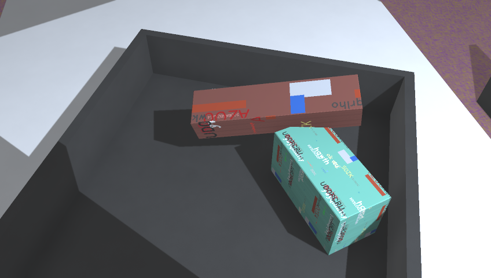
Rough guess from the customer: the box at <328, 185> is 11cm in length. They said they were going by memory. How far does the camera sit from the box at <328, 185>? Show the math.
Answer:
Physical span ≈ 15.1 cm
Endpoints: (292, 126), (366, 236)
Span in pixels = √((366 - 292)² + (236 - 126)²) = 133 px
Focal length ≈ 420 px
Distance from the camera = focal length · physical span / span in pixels = 420 · 15.1 / 133 = 47.7 cm
